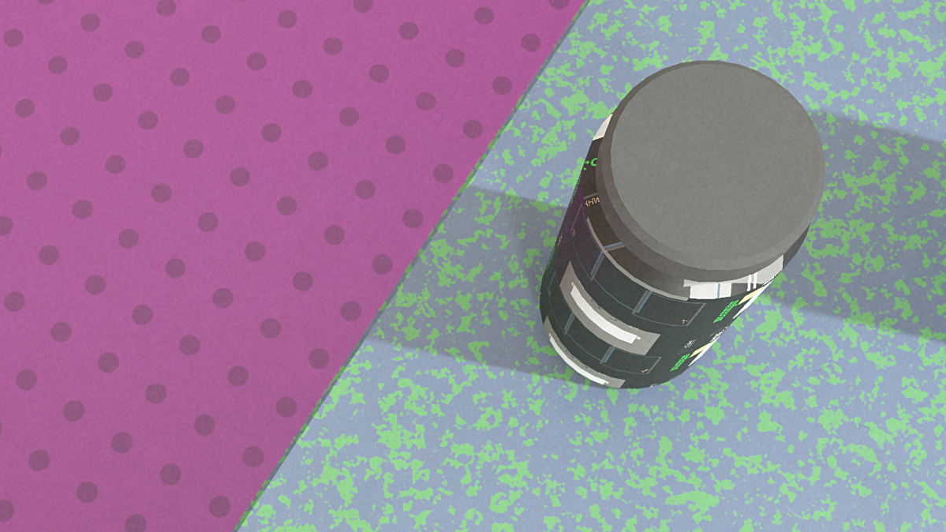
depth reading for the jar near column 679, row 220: 344 mm
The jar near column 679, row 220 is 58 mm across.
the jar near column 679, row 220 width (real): 58 mm
